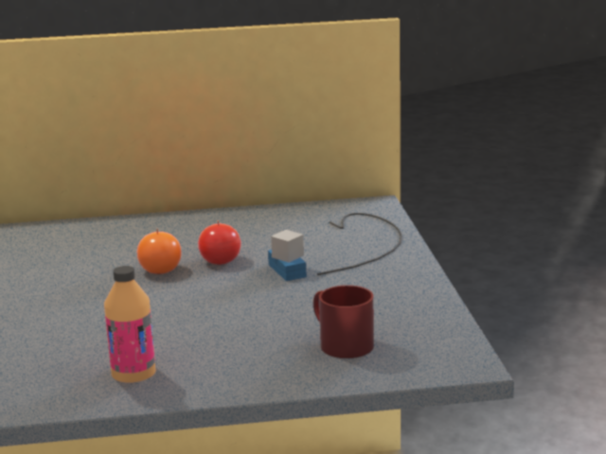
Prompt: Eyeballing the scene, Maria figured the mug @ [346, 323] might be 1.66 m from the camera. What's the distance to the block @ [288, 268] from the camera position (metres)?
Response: 1.91m

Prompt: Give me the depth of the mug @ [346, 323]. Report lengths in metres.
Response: 1.62m

